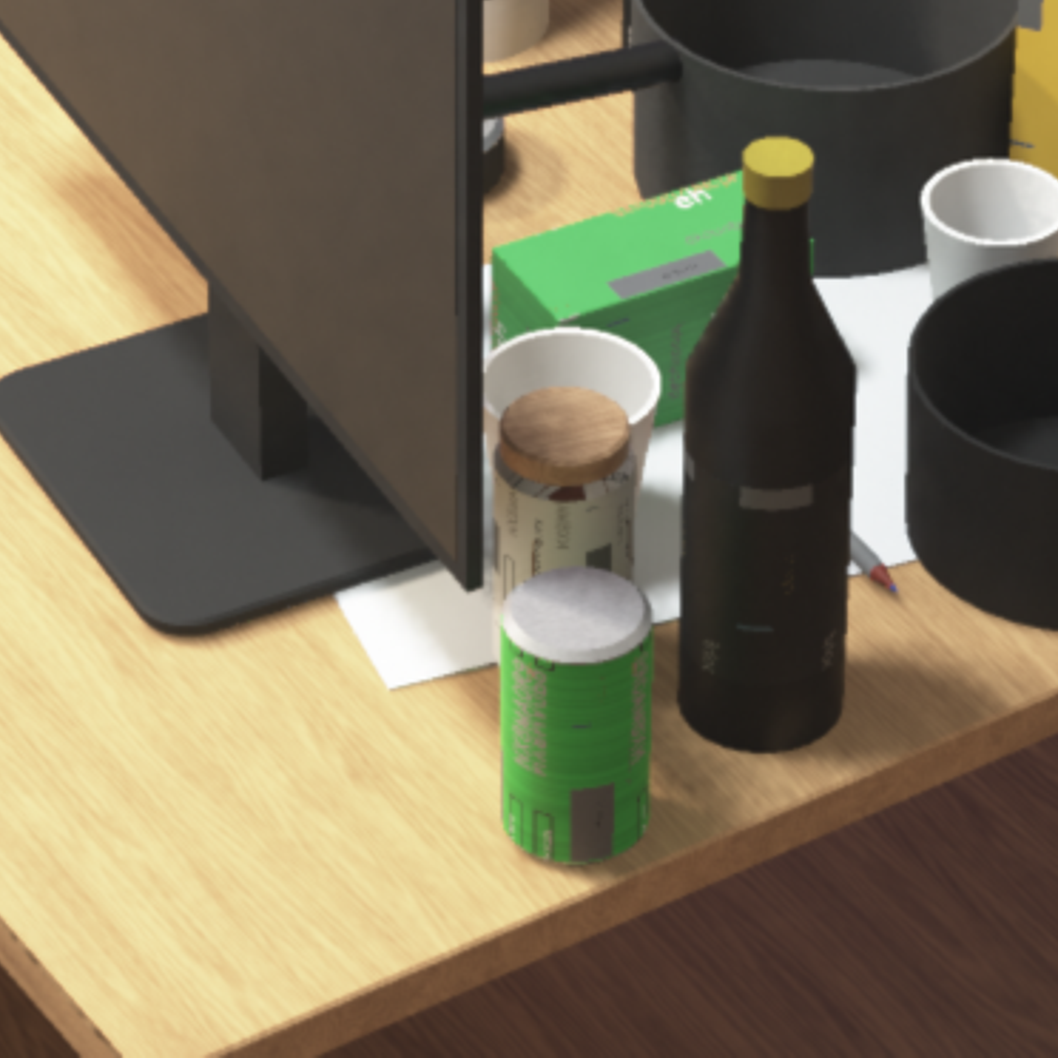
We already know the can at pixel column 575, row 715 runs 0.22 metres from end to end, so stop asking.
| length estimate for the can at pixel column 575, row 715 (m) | 0.22 |
